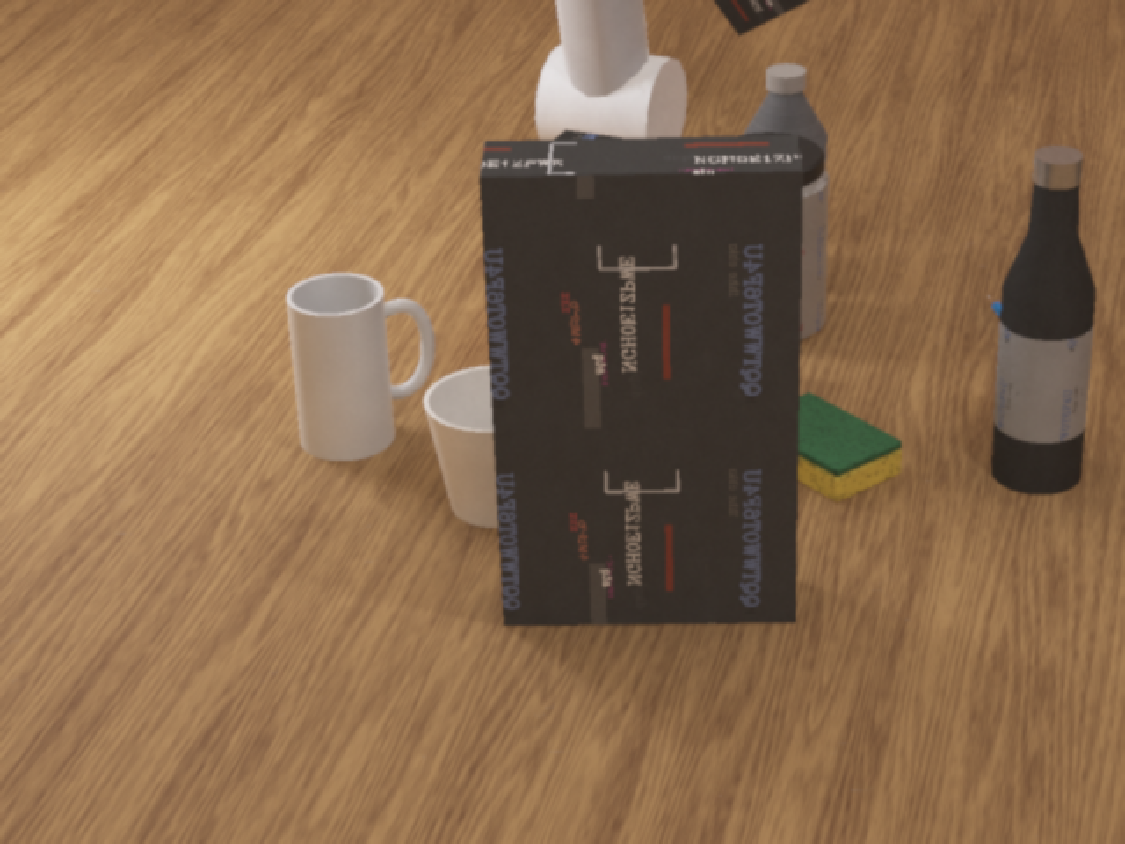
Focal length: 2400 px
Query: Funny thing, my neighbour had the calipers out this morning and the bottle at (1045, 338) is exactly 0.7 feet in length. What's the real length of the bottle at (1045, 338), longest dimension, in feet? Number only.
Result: 0.7
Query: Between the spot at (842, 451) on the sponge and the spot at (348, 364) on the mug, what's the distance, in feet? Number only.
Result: 1
